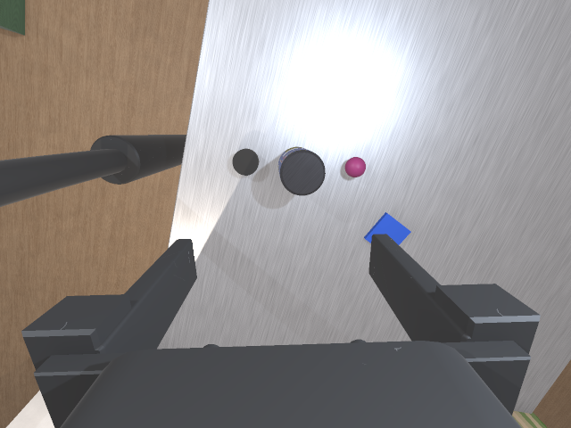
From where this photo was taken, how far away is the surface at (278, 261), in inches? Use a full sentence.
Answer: The camera sees the surface at (278, 261) at a depth of 23 inches.
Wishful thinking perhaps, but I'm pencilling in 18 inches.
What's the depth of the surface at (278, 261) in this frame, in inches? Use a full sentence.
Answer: Seen from the camera, the surface at (278, 261) lies at a depth of 23 inches.
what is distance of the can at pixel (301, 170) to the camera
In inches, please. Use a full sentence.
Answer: The can at pixel (301, 170) has a depth from the camera of 16.4 inches.
